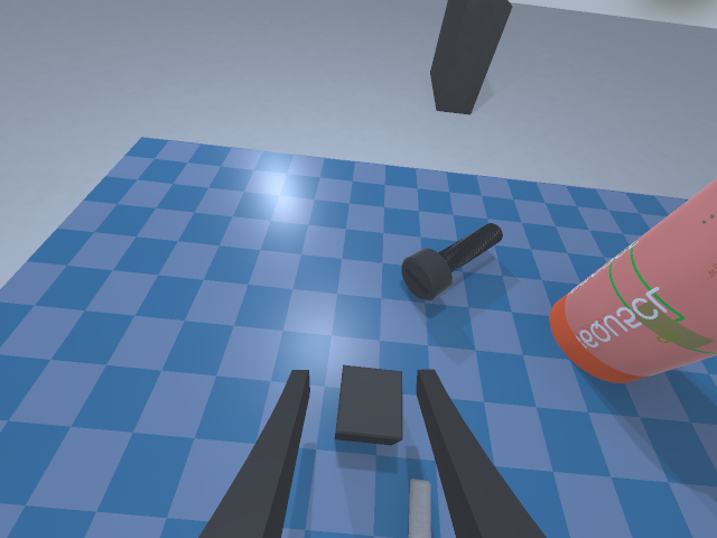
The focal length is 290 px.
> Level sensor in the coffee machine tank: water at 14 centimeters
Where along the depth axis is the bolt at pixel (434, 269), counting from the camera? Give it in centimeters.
16.9 centimeters
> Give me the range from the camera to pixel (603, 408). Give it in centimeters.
16 centimeters
